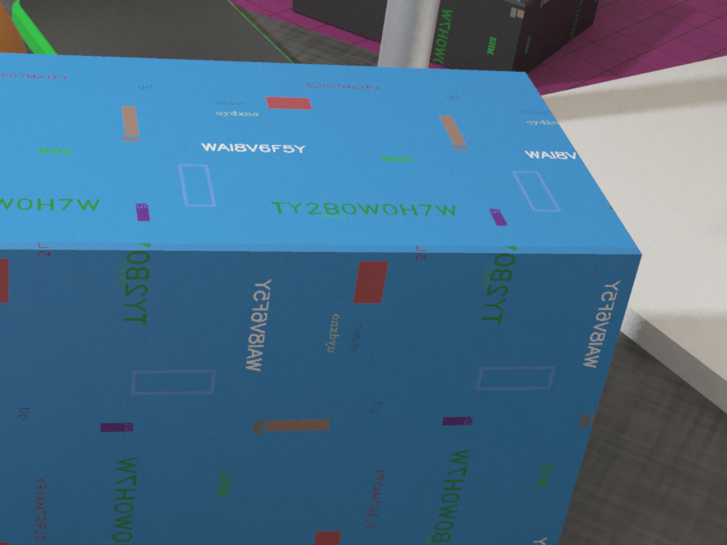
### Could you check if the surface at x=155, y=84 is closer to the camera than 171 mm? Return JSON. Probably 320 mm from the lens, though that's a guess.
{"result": false}

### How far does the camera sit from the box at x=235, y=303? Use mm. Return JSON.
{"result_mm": 219}

